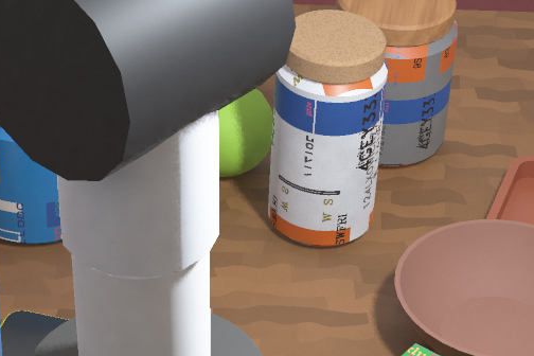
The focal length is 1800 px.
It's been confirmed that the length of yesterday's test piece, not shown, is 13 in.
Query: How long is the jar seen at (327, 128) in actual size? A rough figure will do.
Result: Roughly 5 in at its longest.
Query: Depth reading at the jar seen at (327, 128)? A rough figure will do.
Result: 40 in from the camera.
